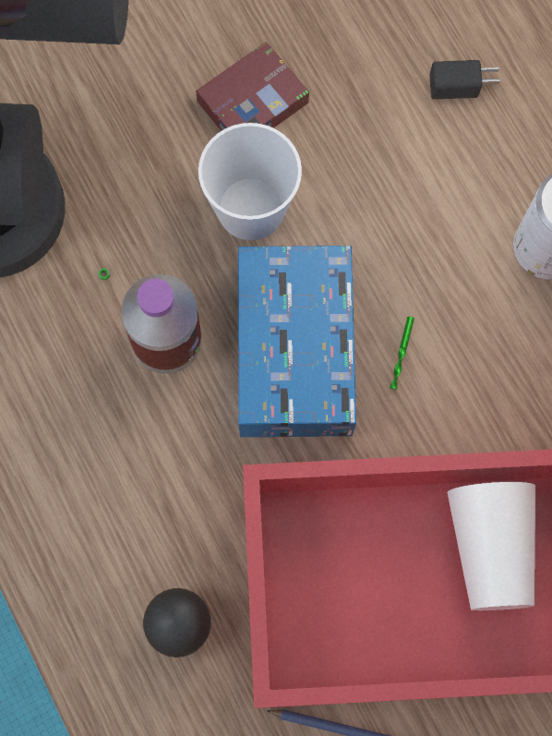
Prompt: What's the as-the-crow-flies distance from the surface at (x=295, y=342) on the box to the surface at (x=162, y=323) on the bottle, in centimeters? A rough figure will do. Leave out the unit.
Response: 13

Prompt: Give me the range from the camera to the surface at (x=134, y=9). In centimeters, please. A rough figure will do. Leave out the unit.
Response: 136

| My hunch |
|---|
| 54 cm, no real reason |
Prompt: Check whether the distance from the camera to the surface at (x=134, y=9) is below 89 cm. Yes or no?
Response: no

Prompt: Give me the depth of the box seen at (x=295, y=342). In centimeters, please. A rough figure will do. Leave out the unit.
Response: 122

